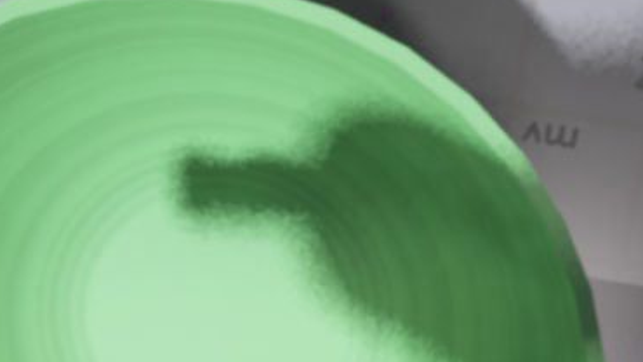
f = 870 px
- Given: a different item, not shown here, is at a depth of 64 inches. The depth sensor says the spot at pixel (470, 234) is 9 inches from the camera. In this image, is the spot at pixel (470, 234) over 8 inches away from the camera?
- Yep
